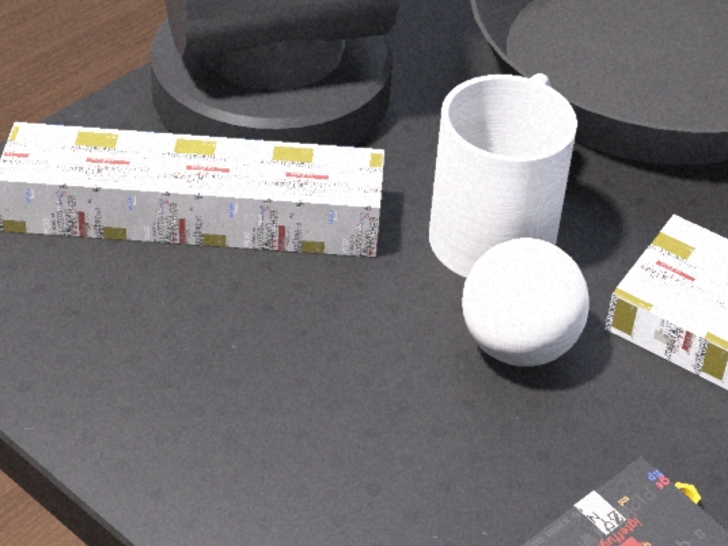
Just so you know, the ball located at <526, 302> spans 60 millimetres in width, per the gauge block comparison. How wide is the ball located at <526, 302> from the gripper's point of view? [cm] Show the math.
Physical size ≈ 6.0 cm (as stated)
Answer: 6.0 cm
